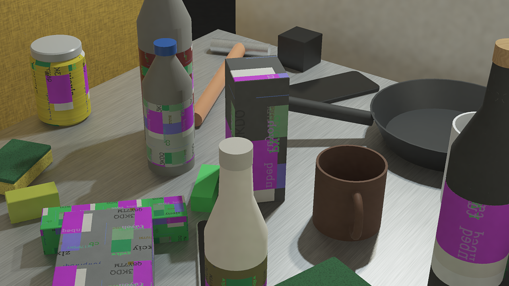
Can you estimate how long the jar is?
Approx. 140 millimetres
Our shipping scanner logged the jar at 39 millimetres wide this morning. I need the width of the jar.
39 millimetres
